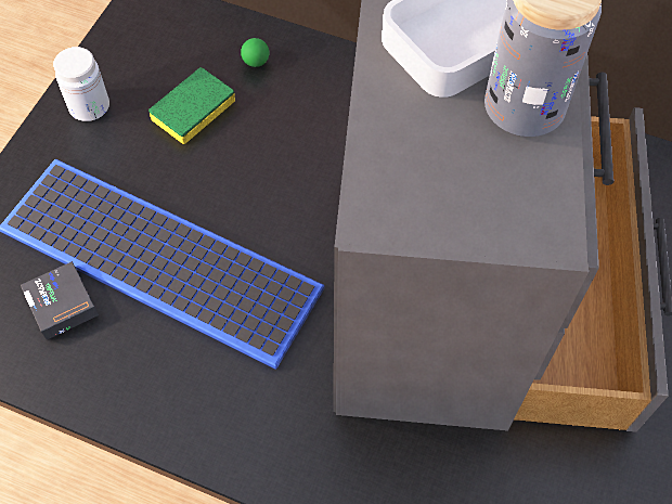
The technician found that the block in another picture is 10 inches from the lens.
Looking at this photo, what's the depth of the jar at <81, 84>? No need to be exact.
Roughly 51 inches from the viewpoint.

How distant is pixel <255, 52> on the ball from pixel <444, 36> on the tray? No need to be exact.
Around 21 inches.

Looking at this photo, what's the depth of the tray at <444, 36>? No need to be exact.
Depth: 36 inches.

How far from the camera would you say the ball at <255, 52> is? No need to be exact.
That's 54 inches.

